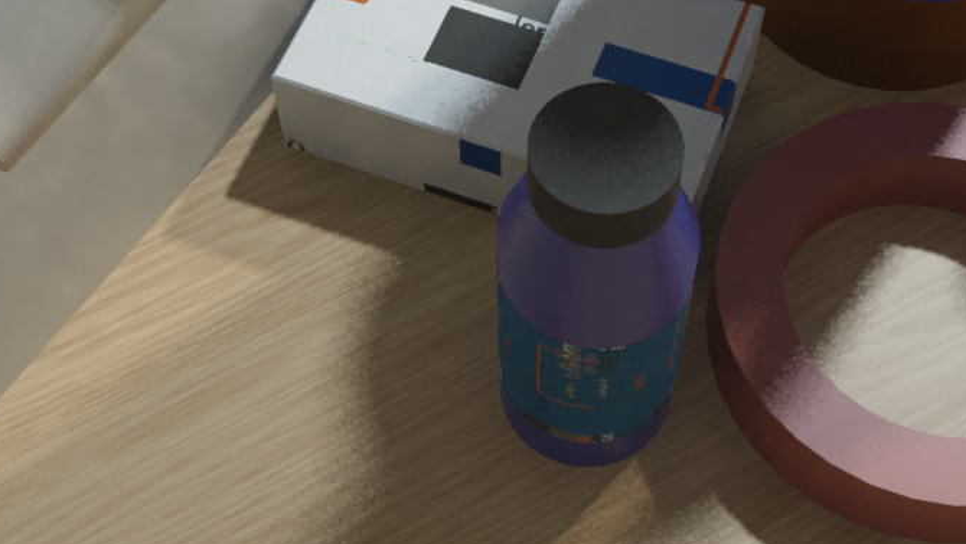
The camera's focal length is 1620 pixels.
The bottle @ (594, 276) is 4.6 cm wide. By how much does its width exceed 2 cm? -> That would be 2.6 cm.
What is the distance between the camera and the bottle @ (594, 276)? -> That's 36.6 cm.
